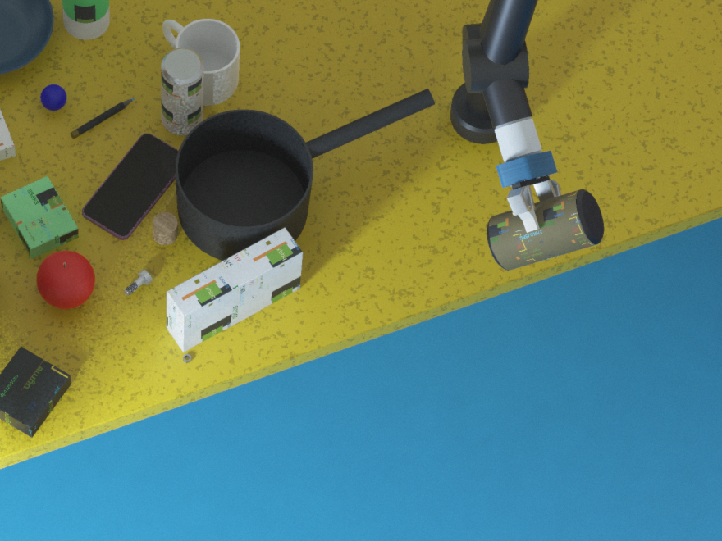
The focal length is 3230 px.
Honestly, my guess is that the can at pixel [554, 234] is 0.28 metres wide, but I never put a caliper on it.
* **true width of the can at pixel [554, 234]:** 0.06 metres.
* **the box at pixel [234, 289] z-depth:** 3.9 metres.
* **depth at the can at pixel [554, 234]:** 3.69 metres.
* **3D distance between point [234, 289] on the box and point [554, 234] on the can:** 0.42 metres.
